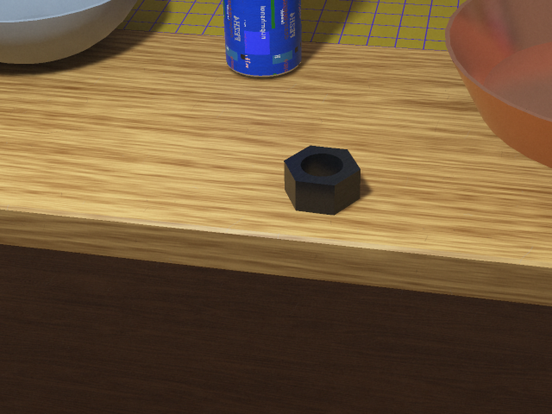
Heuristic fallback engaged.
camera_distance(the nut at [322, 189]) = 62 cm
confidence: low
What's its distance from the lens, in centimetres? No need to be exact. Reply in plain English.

Looks like 58 cm.

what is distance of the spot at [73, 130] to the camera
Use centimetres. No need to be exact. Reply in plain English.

The depth is 68 cm.

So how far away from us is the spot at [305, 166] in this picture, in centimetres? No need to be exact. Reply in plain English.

Maybe 61 cm.

